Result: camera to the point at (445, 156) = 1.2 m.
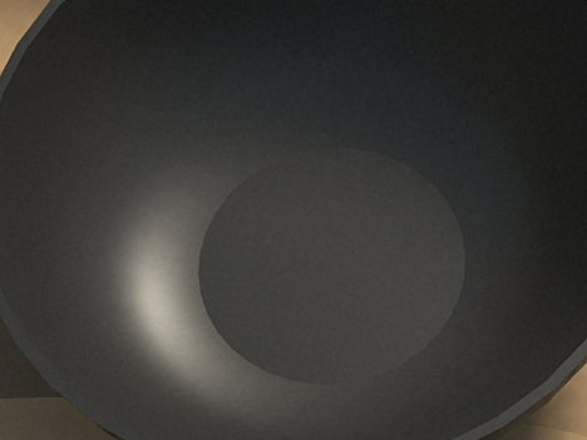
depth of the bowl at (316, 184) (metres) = 1.201
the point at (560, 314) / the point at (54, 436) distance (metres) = 0.151
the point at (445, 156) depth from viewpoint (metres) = 1.2
